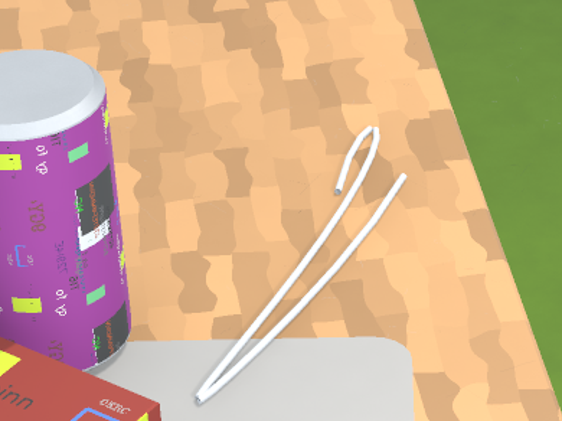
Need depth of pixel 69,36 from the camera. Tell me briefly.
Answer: The depth of pixel 69,36 is 109.7 cm.
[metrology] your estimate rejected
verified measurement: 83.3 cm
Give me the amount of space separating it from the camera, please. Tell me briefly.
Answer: In camera coordinates, pixel 69,36 has a depth of 83.3 cm.
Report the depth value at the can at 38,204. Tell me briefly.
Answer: Along the camera's viewing axis, the can at 38,204 is 60.7 cm out.
